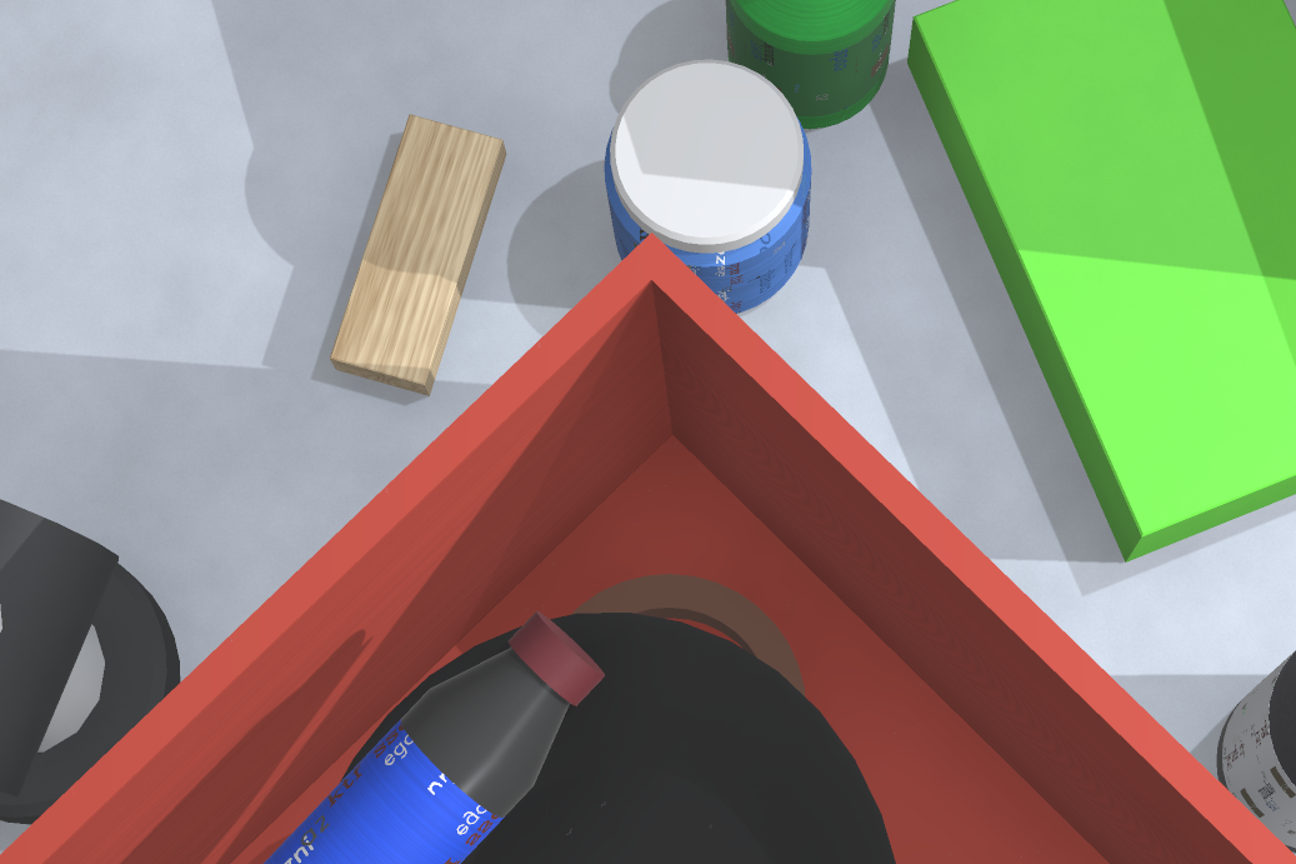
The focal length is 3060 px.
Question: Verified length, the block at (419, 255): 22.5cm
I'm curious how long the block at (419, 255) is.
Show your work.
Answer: Real span: about 22.5 cm, as given
There's nothing to calculate: the length is 22.5 cm.
